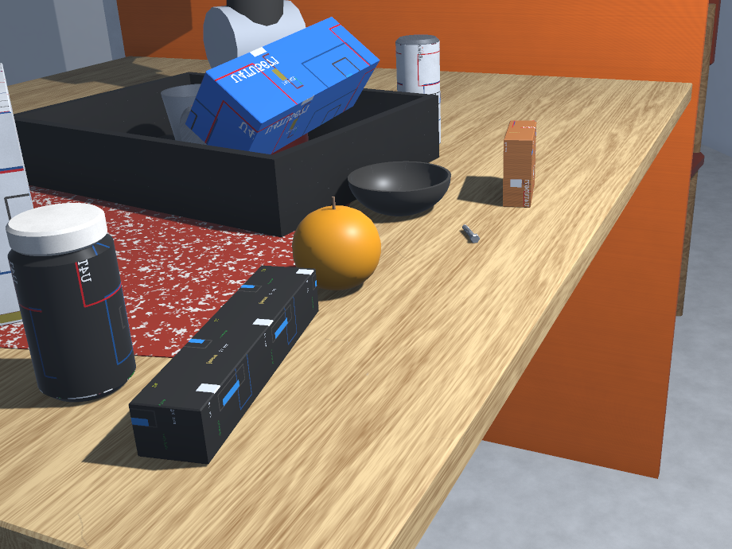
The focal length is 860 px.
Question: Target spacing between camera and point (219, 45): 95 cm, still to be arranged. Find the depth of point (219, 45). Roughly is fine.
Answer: 128 cm.

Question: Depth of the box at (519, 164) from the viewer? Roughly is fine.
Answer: 83 cm.

